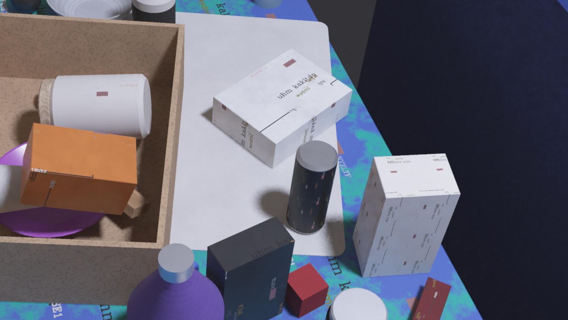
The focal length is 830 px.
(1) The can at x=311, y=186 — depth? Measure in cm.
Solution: 103.9 centimetres
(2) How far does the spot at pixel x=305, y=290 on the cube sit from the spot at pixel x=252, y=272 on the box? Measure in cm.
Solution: 11.7 centimetres
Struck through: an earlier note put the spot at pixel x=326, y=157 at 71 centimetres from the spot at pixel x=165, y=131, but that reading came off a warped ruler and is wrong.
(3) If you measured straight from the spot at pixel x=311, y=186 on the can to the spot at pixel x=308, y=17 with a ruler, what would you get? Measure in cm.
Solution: 48.5 centimetres
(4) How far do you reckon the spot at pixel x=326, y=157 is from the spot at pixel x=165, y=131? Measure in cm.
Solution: 29.3 centimetres
